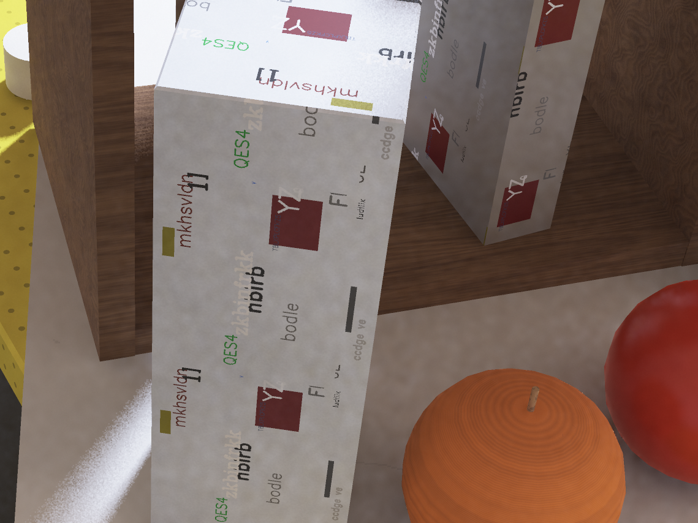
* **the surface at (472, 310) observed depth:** 0.653 m
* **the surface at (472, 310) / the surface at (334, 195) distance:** 0.229 m
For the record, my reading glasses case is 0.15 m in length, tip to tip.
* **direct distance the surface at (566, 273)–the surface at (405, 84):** 0.256 m
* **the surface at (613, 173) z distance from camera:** 0.71 m
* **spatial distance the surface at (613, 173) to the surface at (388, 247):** 0.125 m
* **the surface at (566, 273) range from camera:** 0.666 m
